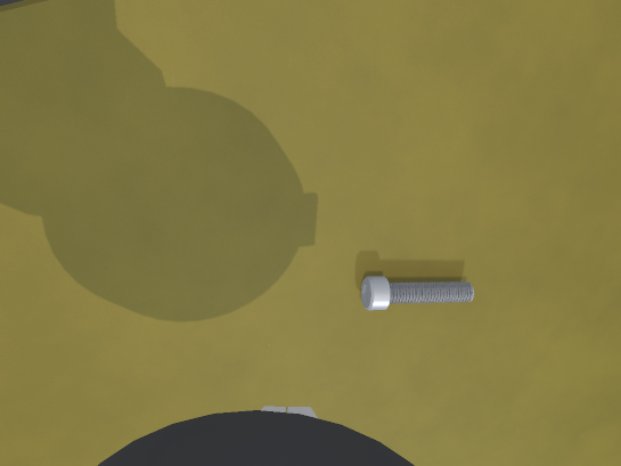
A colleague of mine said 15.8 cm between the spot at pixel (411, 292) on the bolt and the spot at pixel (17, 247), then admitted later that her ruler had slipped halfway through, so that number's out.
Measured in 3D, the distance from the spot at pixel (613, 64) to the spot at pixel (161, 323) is 27.5 cm.
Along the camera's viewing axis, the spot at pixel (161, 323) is 26.8 cm out.
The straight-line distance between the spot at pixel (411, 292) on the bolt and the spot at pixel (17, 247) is 19.7 cm.
